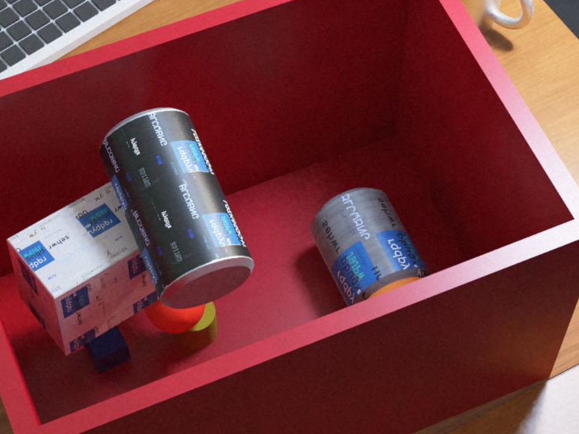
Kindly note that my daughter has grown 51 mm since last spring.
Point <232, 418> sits 878 mm from the camera.
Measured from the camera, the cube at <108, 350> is 1043 mm away.
